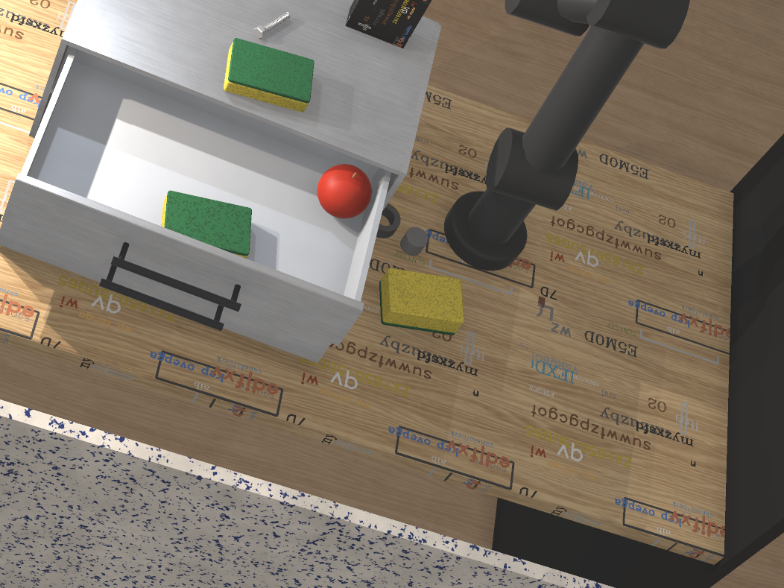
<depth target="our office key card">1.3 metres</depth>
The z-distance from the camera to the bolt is 2.42 metres.
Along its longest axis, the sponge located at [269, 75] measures 0.11 metres.
